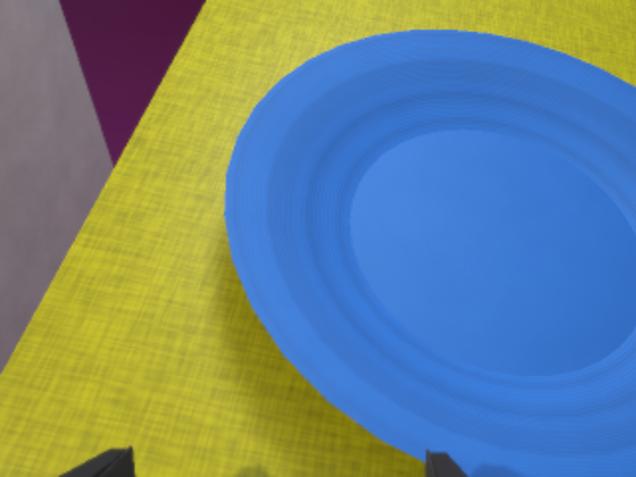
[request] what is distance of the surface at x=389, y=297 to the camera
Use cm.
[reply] 19.9 cm
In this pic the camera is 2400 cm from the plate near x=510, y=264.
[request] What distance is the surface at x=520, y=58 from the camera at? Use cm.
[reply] 27.4 cm
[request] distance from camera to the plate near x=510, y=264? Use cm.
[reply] I think there's been a mix-up: it looks like 21.4 cm, not 2400 cm.
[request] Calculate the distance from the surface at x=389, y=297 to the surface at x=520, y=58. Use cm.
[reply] 14.9 cm
